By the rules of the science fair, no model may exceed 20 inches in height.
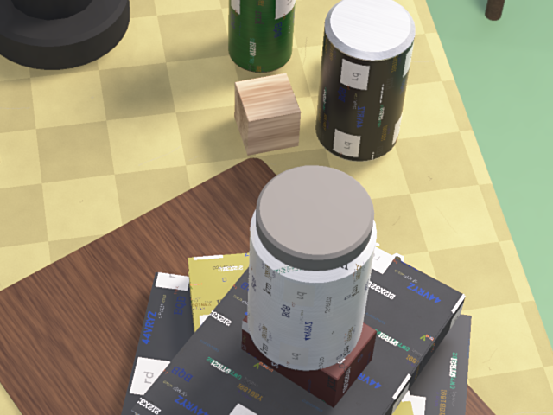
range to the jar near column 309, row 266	29 inches
